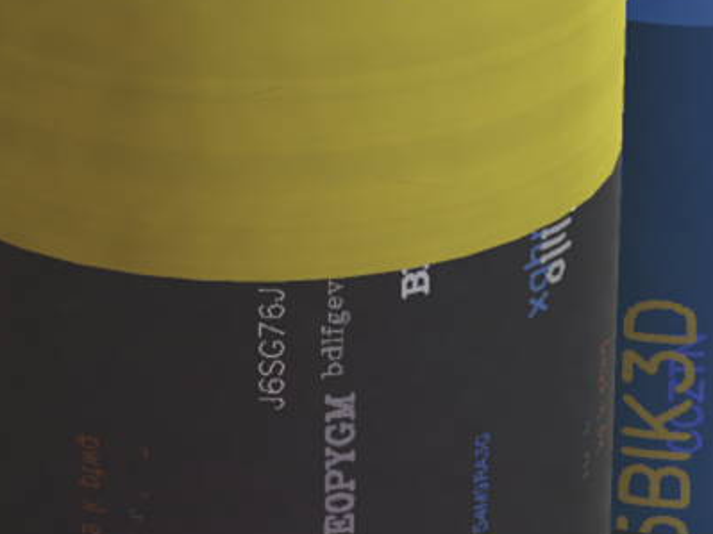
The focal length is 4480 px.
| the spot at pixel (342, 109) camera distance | 50 cm |
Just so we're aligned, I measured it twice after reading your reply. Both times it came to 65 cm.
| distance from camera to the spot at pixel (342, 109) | 65 cm |
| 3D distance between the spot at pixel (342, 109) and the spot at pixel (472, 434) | 6 cm |
